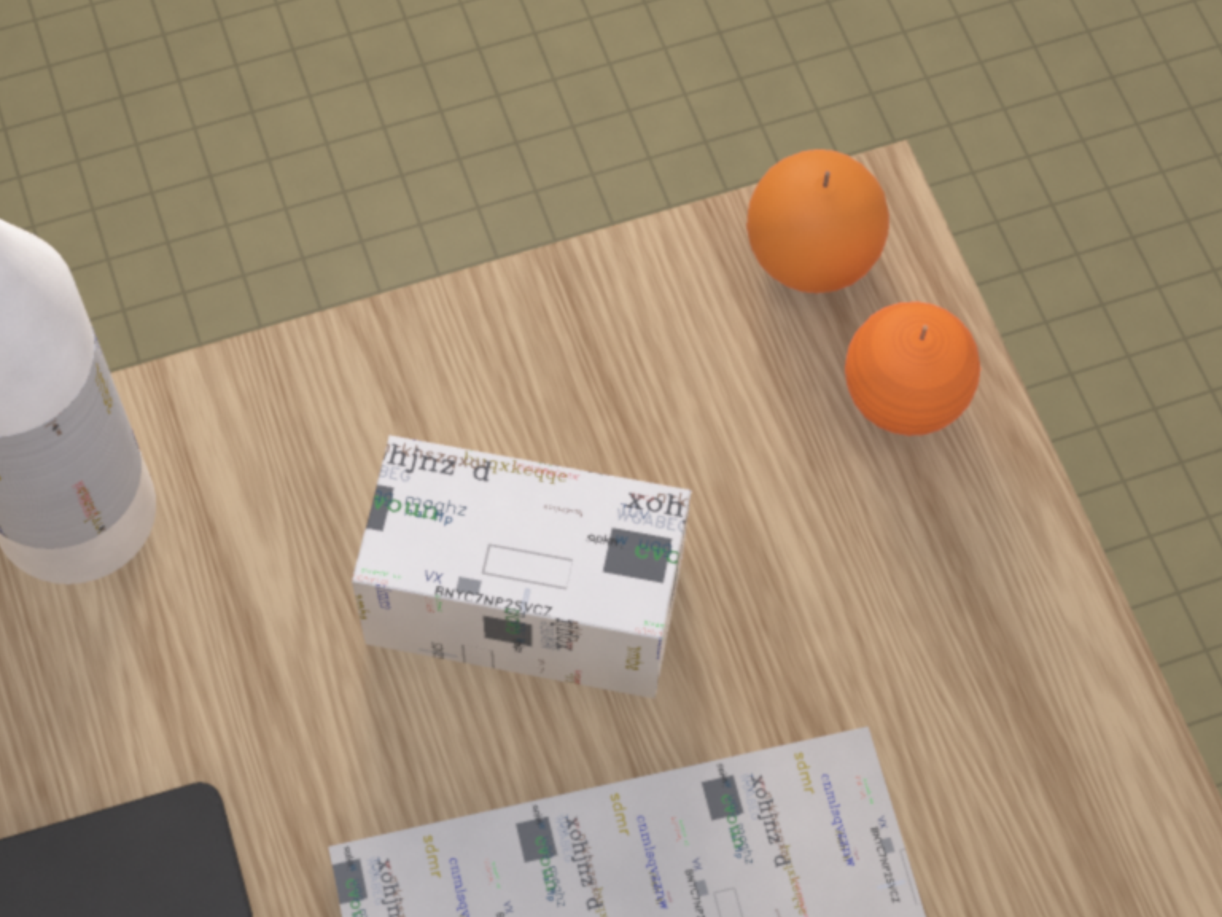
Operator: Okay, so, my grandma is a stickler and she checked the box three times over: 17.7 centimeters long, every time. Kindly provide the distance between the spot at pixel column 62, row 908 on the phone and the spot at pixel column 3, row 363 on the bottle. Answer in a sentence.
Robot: I get 32.6 centimeters.
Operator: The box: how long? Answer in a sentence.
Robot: It's 17.7 centimeters long.
